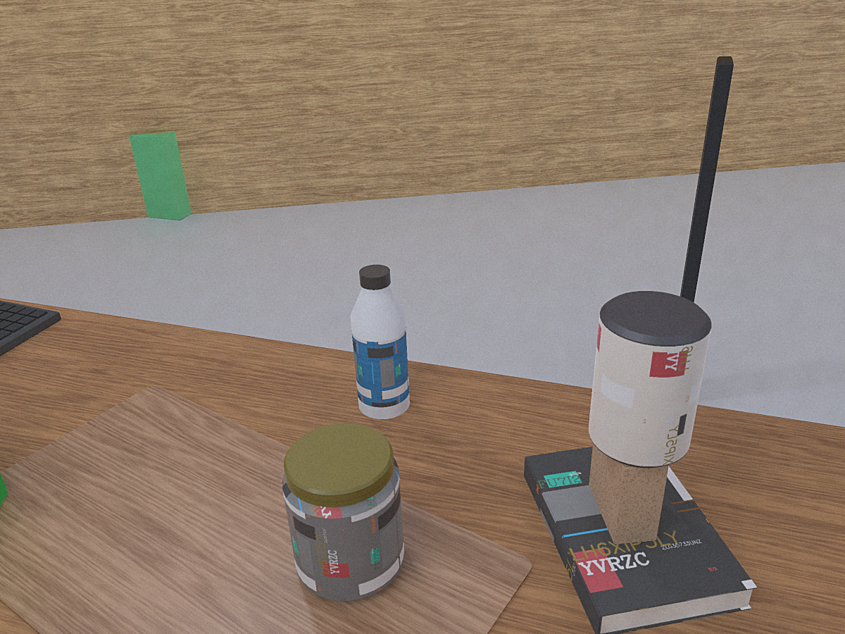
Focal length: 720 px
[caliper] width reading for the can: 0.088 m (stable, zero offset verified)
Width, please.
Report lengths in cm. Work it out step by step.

Physical span ≈ 8.8 cm (from the question)
There's nothing to calculate: the width is 8.8 cm.
